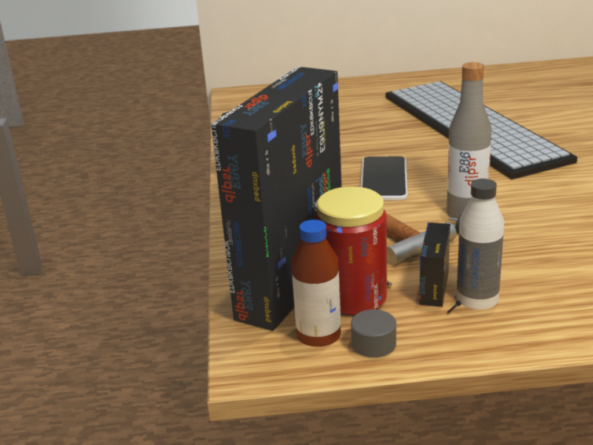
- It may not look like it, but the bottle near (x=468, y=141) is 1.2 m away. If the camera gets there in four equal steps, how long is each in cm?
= 30
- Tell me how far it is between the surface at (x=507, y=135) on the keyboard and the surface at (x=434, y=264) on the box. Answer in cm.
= 53.4
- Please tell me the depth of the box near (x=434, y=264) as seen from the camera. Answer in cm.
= 104.5
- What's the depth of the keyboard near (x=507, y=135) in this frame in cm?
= 149.3
